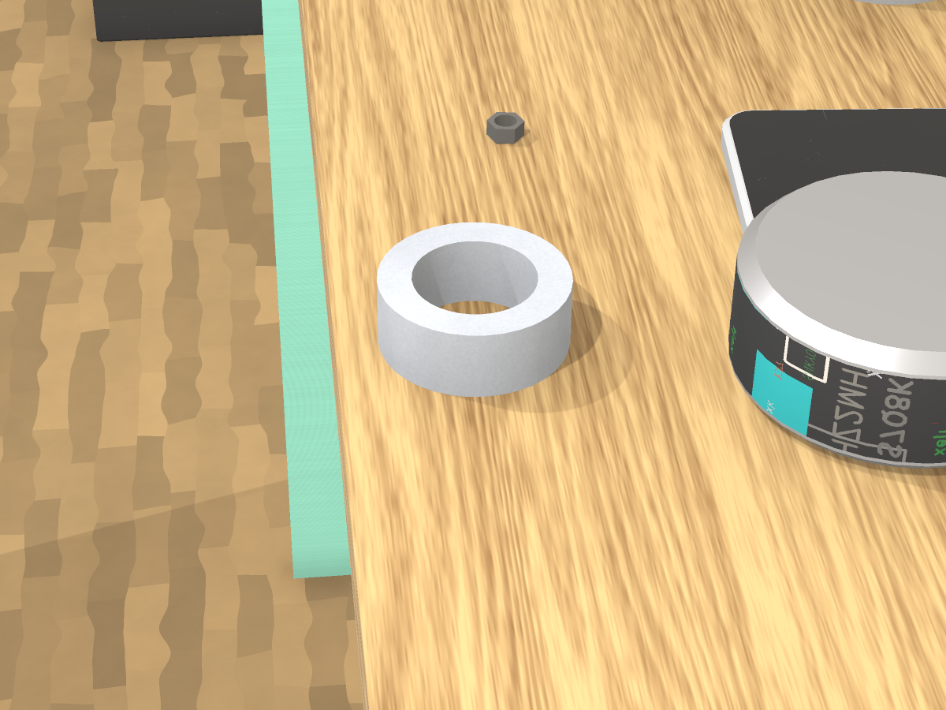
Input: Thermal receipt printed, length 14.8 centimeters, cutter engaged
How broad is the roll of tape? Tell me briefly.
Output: Maybe 4.8 centimeters.
